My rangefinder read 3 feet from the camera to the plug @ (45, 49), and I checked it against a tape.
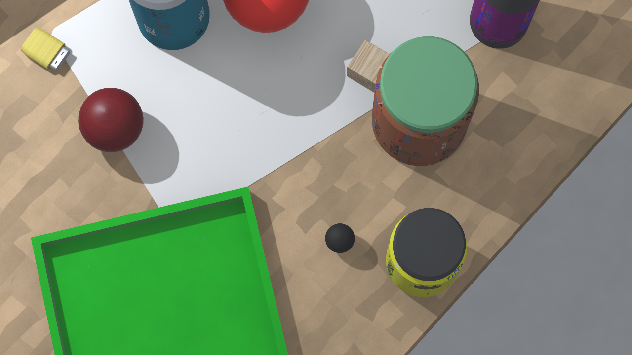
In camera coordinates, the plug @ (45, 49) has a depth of 3 feet.
